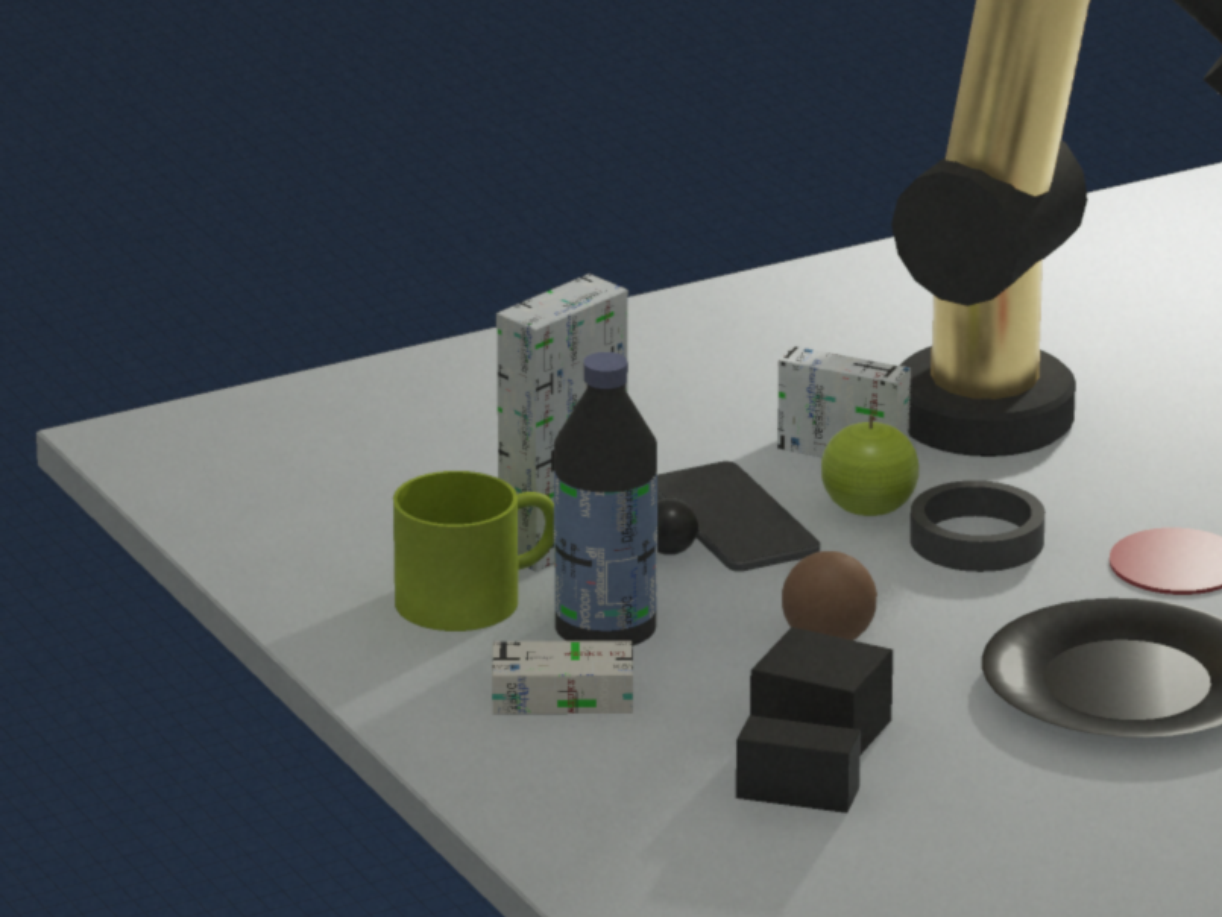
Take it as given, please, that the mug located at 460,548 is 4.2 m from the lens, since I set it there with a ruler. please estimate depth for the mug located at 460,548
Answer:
4.2 m
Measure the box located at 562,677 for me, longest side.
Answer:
0.09 m
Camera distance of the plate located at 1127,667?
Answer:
4.2 m
